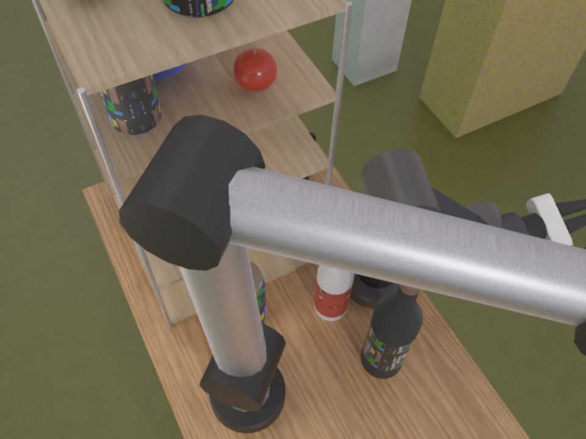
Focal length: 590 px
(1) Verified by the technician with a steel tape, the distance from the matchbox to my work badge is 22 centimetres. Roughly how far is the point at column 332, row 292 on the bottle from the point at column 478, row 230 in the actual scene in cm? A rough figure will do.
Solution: 49 centimetres
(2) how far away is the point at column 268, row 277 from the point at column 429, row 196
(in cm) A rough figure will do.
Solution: 39 centimetres
